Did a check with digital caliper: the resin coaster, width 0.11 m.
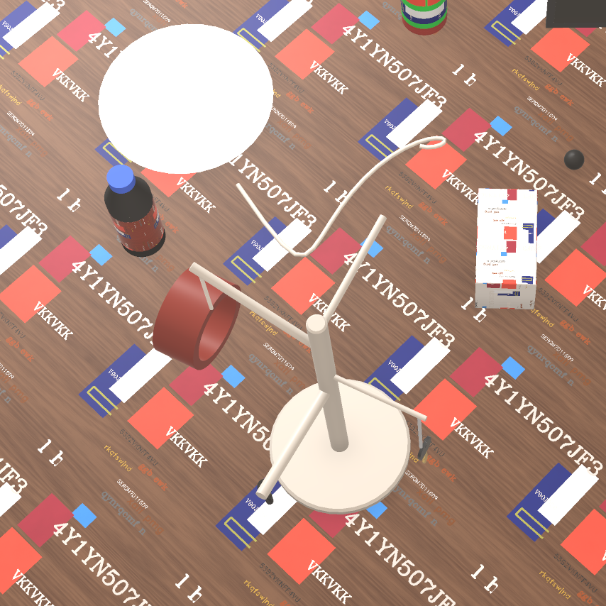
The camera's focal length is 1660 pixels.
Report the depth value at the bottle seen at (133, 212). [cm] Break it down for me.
Real size ≈ 5.2 cm
Edges: (111, 219), (154, 202)
Size in the image = √((154 - 111)² + (219 - 202)²) = 46 px
Distance = focal length · real size / size in the image = 1660 · 5.2 / 46 = 187.7 cm
